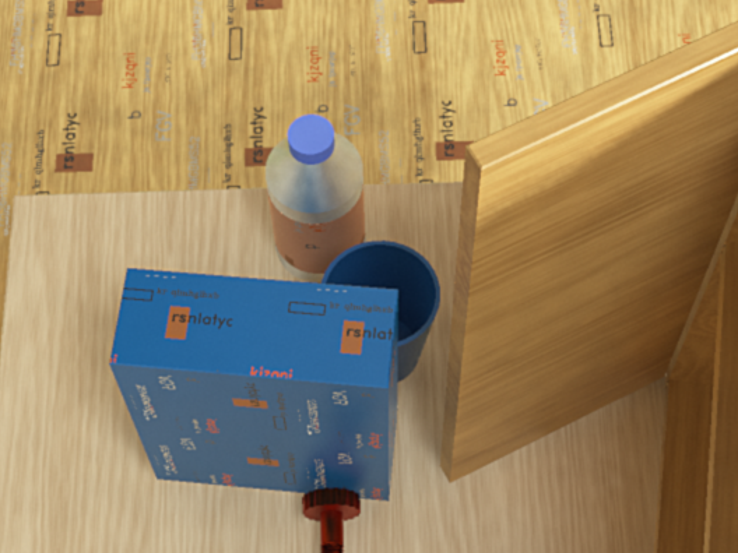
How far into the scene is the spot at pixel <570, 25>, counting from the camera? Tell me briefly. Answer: Maybe 207.6 cm.
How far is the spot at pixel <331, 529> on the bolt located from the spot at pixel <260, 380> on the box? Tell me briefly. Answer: 17.4 cm or so.
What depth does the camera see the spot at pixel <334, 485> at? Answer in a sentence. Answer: I'd estimate 102 cm.
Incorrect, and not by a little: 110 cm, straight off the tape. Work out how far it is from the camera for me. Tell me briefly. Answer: Using the given value, 110 cm.
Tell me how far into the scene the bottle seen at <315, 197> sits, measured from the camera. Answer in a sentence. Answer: The camera is 109.5 cm from the bottle seen at <315, 197>.
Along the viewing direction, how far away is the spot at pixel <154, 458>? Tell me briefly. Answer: 108.8 cm.
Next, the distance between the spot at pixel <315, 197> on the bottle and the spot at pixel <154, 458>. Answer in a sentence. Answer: I get 21.7 cm.
